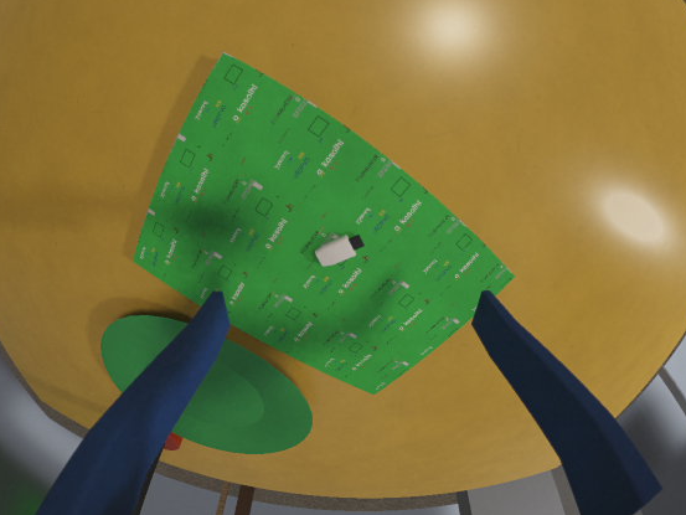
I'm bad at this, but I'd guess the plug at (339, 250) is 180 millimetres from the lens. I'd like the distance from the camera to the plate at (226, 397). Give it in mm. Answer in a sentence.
The plate at (226, 397) sits about 264 millimetres away.
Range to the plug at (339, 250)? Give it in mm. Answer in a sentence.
It's about 171 millimetres away.
